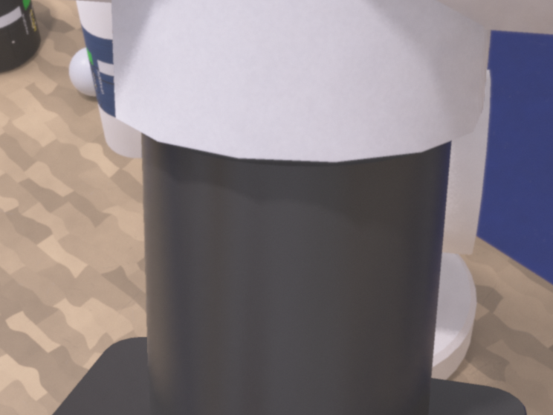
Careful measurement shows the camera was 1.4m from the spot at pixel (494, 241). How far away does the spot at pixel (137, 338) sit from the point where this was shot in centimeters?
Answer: 21.5cm.
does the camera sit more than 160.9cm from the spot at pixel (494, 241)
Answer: No.
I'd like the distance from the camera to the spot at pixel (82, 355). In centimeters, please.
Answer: 51.1cm.
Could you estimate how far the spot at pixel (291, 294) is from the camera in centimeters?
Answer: 15.2cm.
